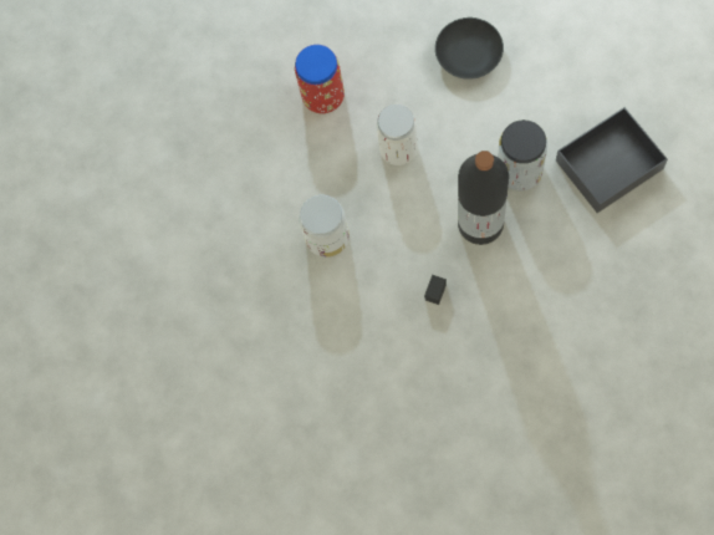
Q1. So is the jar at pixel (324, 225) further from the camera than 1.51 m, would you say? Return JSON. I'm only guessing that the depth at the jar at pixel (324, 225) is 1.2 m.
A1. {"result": true}

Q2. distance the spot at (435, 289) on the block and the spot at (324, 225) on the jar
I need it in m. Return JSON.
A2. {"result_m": 0.24}

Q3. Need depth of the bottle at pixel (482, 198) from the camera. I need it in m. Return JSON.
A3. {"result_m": 2.09}

